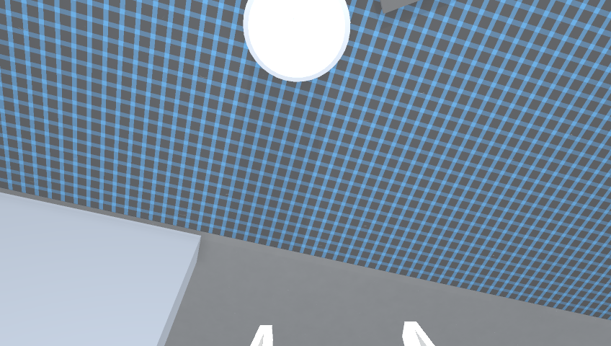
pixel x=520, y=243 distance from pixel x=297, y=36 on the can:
40 cm
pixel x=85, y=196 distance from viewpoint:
45 cm
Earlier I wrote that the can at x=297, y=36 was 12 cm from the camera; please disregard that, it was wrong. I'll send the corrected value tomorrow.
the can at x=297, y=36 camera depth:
26 cm
